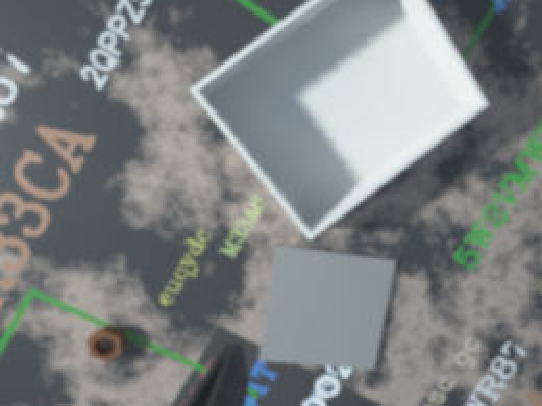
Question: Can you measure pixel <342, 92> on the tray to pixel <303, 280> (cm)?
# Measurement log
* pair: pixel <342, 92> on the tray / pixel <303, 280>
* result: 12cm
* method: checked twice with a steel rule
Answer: 12

